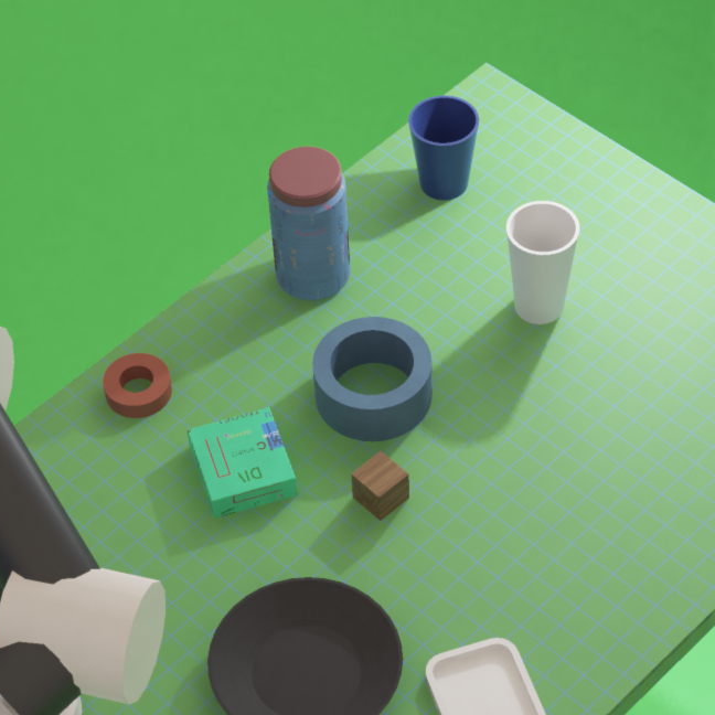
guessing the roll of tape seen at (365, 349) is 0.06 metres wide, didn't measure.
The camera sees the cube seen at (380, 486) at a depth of 1.89 metres.
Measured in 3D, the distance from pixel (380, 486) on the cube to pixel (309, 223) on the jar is 0.26 metres.
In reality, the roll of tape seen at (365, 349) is 0.11 metres wide.
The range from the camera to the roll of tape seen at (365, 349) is 2.01 metres.
